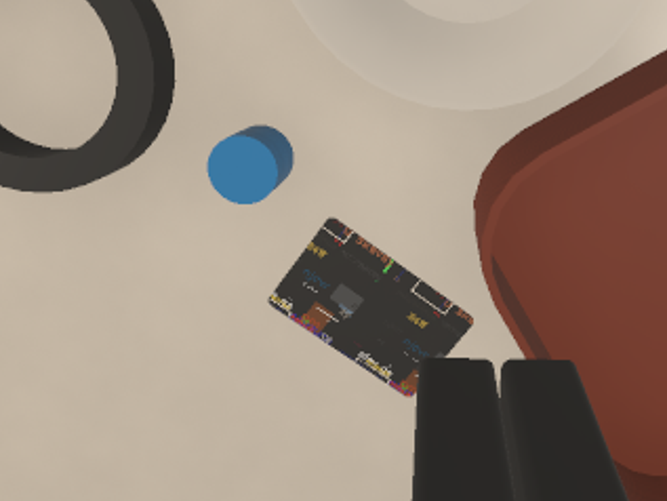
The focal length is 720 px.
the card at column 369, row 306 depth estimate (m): 0.346
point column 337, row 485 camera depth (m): 0.378
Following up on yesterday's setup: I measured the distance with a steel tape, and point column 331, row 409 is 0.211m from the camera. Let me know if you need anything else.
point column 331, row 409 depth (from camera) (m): 0.211
